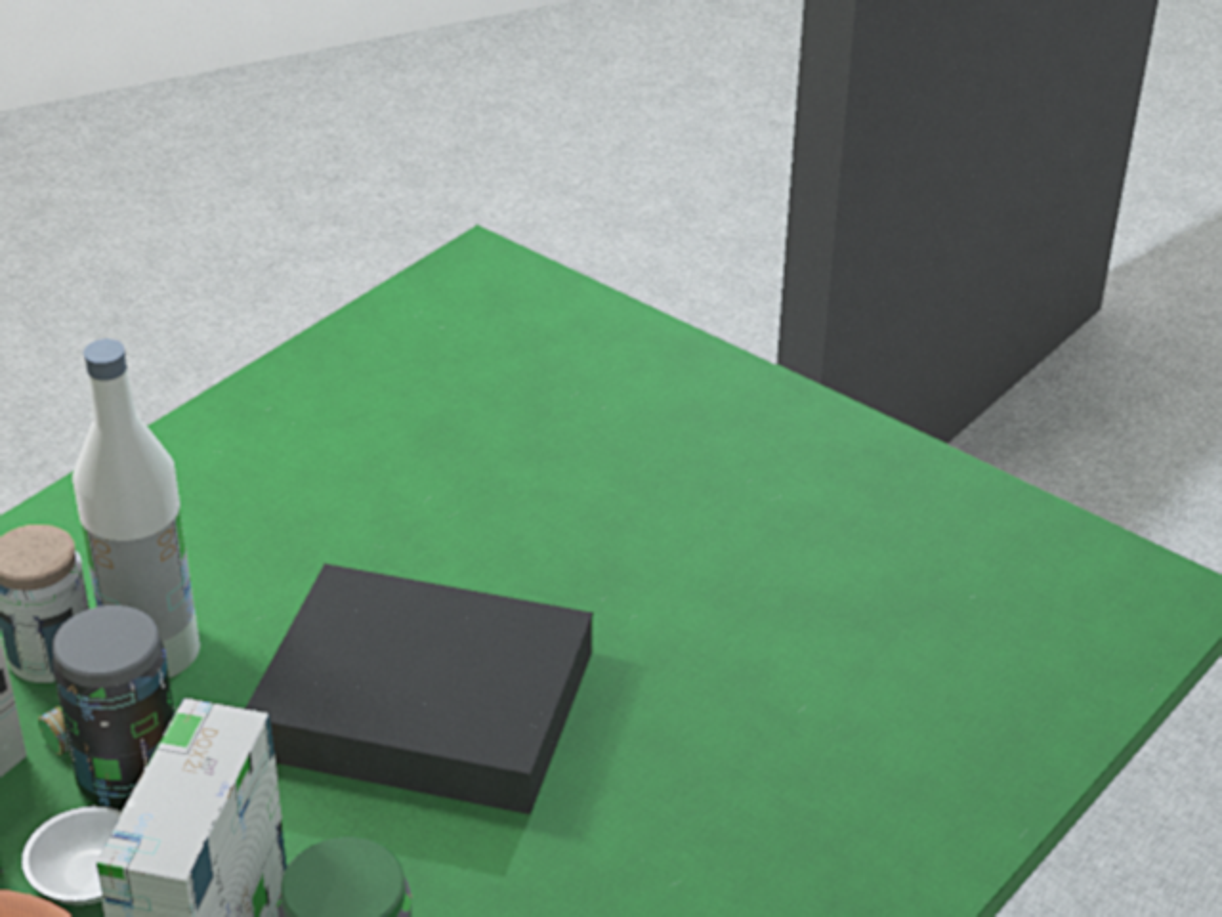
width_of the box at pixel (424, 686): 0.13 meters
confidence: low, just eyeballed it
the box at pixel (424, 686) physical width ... 0.24 meters
